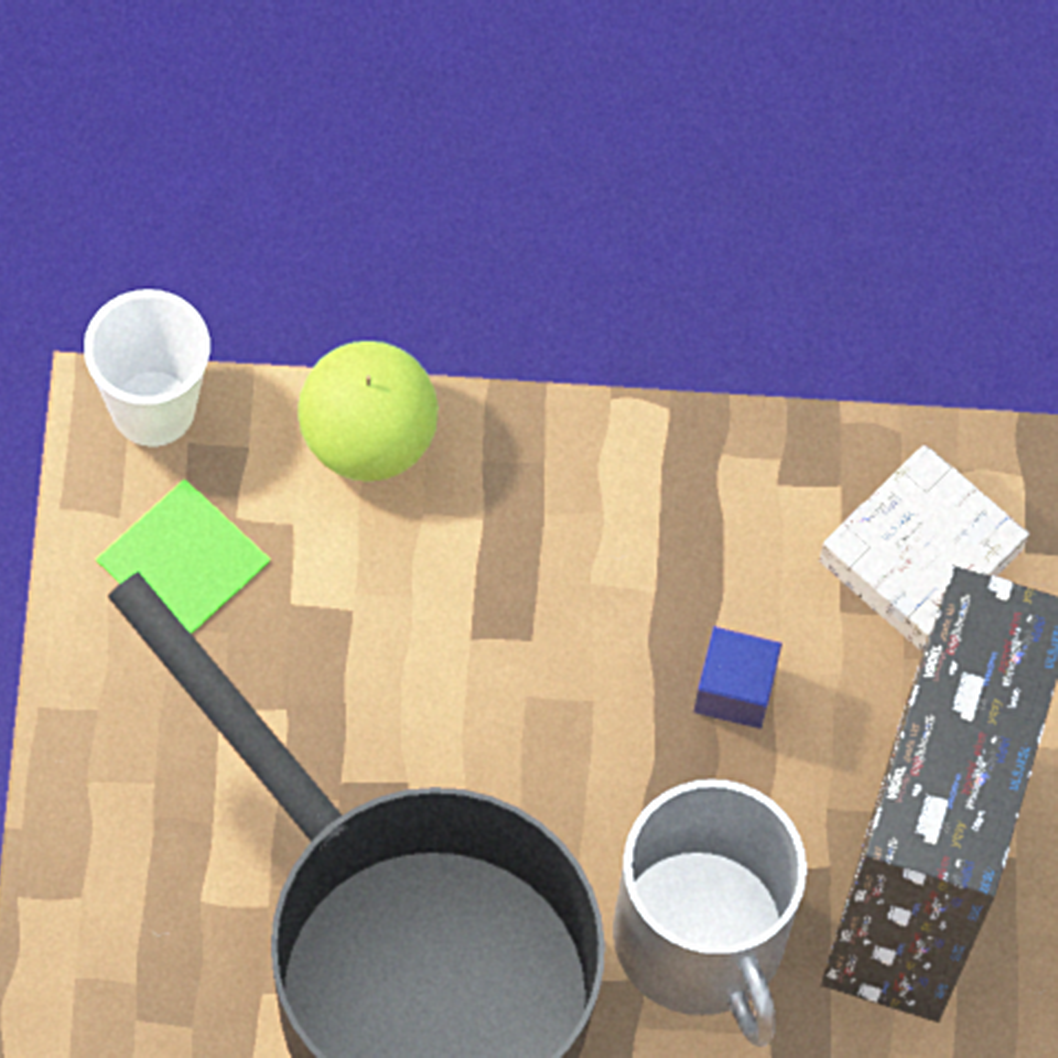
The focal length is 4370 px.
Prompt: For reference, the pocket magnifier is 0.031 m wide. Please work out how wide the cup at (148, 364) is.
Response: 0.06 m

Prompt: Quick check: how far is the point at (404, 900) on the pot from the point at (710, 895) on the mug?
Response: 0.16 m

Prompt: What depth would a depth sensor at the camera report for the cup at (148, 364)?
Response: 2.44 m

